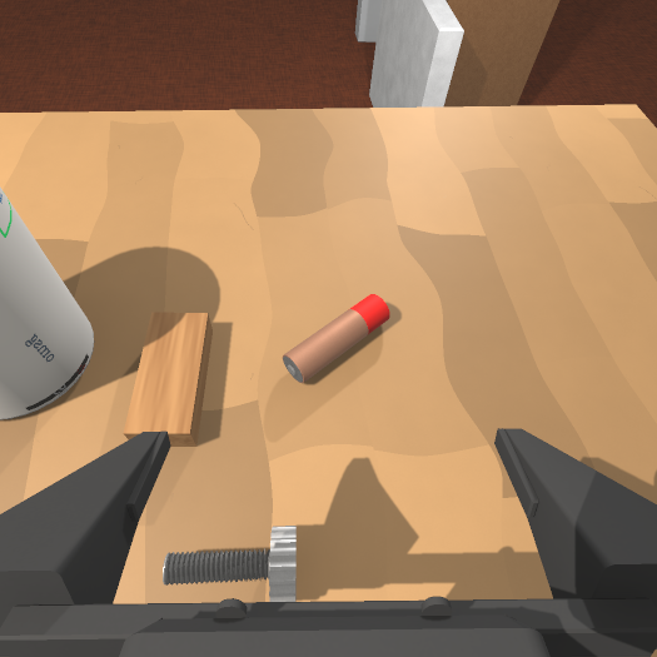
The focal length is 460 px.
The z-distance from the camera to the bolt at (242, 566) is 18.3 cm.
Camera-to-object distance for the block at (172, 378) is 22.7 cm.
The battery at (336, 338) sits 24.5 cm from the camera.
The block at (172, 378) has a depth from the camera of 22.7 cm.
